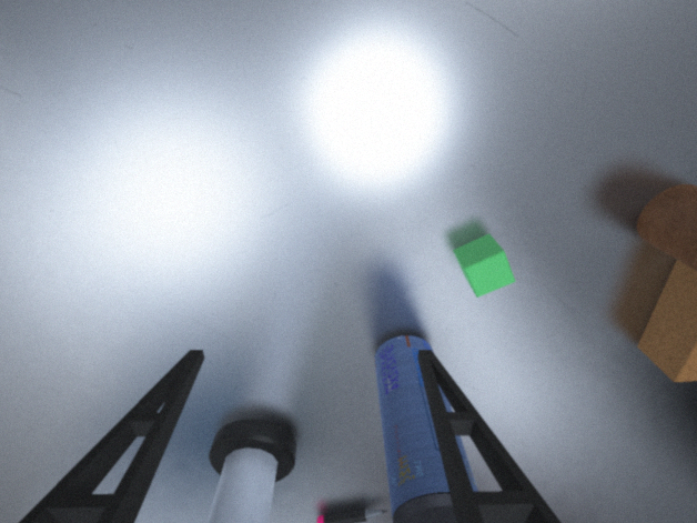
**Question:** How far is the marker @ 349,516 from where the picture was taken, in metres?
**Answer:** Approximately 0.441 m.

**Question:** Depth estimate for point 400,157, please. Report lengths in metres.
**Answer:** Approximately 0.226 m.

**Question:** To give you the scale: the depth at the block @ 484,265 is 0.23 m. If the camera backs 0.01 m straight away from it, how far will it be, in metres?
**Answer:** 0.24 m.

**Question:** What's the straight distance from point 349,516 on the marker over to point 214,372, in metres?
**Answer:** Approximately 0.275 m.

